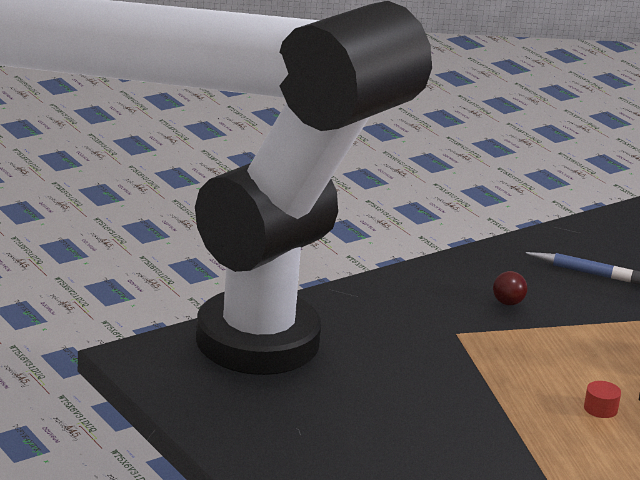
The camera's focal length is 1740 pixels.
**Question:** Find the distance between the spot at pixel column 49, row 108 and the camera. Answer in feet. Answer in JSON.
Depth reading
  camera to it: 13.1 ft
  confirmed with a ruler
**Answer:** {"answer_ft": 13.1}

